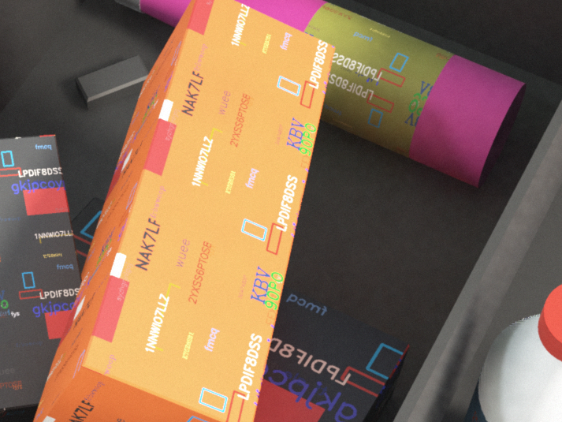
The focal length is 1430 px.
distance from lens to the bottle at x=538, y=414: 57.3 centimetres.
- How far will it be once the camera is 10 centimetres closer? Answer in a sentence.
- That comes to 47.3 centimetres.
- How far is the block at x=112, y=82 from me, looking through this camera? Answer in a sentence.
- The depth is 80.4 centimetres.
